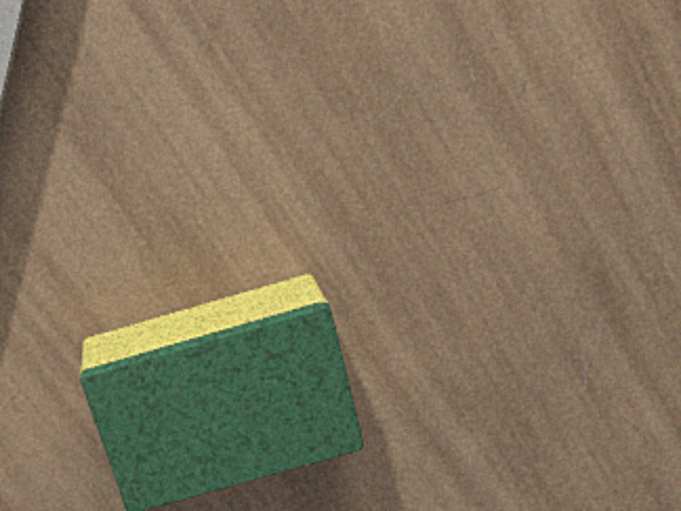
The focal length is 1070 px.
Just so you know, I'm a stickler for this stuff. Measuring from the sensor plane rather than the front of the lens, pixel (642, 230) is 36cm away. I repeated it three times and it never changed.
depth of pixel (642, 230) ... 36cm.
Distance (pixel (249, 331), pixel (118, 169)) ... 6.4cm.
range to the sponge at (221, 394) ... 31.4cm.
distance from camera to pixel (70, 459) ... 34.5cm.
